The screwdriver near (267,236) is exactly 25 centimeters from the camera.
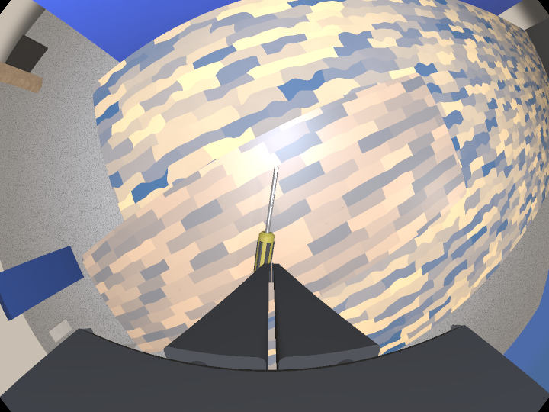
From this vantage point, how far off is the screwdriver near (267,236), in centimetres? Using the given value, 25 centimetres.
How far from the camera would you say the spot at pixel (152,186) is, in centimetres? 26.4 centimetres.
